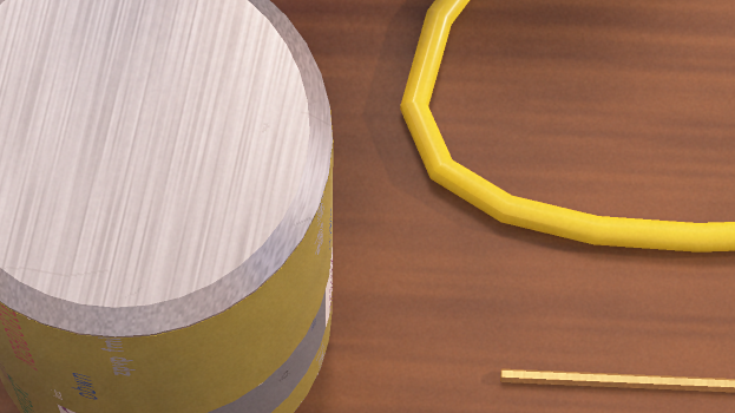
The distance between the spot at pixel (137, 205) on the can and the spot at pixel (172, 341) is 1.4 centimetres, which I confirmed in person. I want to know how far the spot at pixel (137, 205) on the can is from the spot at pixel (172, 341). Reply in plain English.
Between the spot at pixel (137, 205) on the can and the spot at pixel (172, 341), the distance is 1.4 centimetres.

